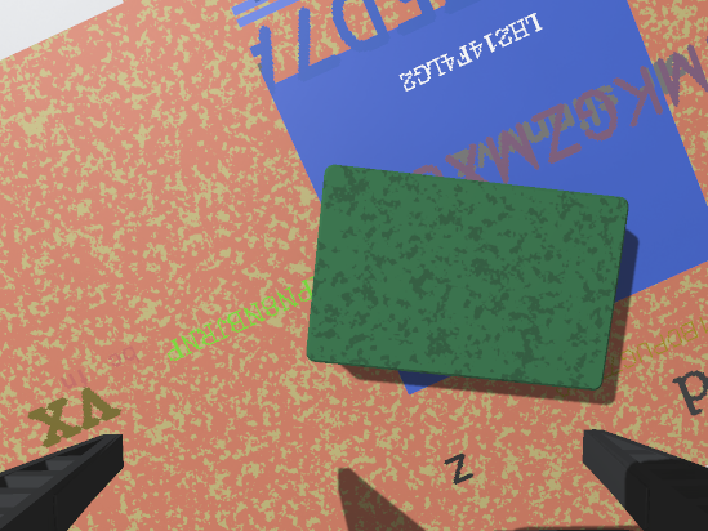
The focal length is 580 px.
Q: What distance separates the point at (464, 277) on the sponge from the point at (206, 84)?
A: 4.6 inches
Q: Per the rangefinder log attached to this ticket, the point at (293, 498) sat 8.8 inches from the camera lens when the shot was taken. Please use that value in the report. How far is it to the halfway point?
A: 4.4 inches
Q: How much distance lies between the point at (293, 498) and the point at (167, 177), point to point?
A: 5.2 inches
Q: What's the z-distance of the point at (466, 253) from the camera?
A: 7.4 inches
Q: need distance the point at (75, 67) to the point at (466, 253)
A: 6.1 inches
